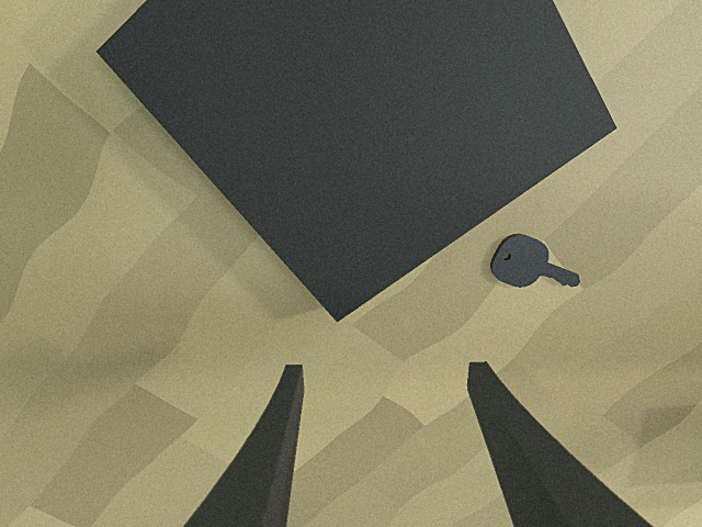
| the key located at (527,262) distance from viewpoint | 21.1 cm |
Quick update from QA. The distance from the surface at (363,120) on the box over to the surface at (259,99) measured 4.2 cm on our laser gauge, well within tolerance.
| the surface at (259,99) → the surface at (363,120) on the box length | 4.2 cm |
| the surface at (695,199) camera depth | 20.5 cm |
